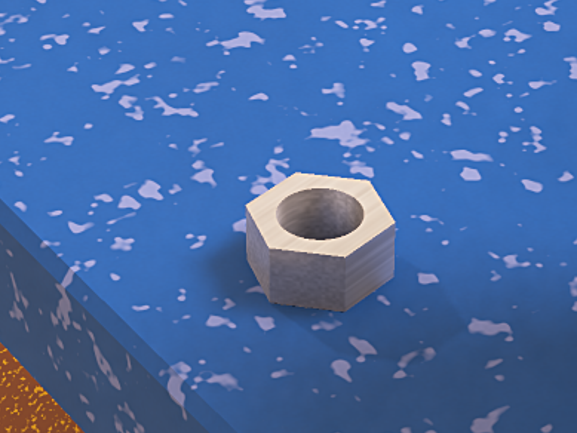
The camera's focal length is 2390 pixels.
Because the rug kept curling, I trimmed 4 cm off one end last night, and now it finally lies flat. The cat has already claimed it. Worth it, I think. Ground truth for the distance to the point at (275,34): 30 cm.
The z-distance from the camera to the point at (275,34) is 30 cm.
